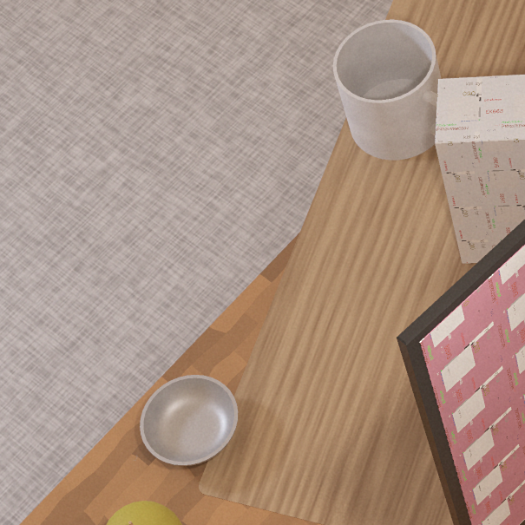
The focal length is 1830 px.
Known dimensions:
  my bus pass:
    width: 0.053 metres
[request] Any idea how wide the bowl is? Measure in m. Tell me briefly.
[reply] 0.08 metres or so.
